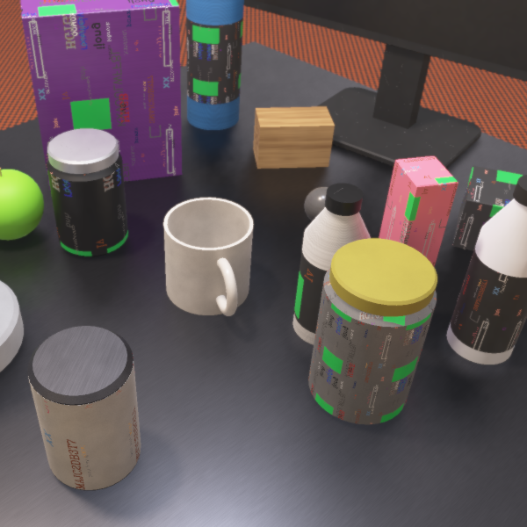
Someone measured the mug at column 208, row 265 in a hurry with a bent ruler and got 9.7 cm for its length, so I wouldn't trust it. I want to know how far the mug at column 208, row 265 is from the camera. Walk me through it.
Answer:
Physical size ≈ 11.8 cm
Endpoints: (208, 198), (208, 314)
Apparent size = 314 - 198 = 116 px
Focal length ≈ 670 px
Depth = focal length × physical size / apparent size = 670 × 11.8 / 116 = 68.2 cm
